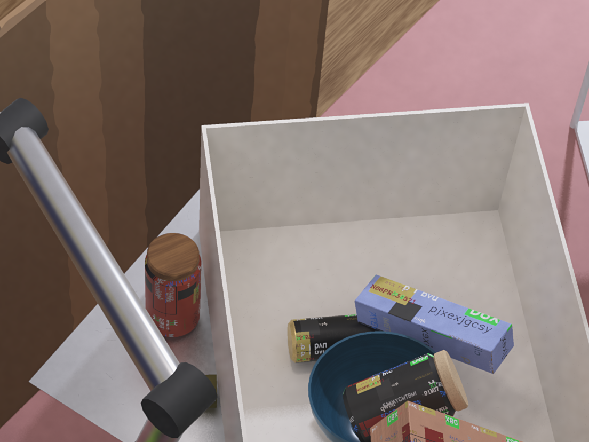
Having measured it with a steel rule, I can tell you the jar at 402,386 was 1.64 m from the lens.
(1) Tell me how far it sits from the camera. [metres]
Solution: 1.64 m.
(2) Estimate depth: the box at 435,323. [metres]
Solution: Approx. 1.73 m.
